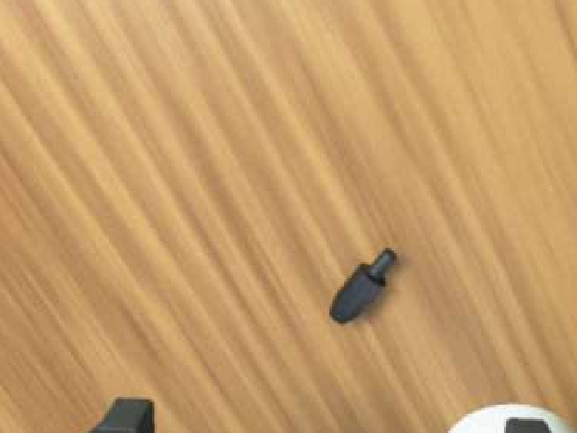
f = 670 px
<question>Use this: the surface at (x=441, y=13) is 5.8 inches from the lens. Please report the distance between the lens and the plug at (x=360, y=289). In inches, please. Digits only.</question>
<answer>6.6</answer>
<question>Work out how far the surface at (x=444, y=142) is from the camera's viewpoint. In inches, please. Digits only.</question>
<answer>6.3</answer>
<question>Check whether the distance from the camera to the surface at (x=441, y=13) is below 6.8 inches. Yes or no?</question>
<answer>yes</answer>
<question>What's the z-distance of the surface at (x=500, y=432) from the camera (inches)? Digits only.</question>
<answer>6.9</answer>
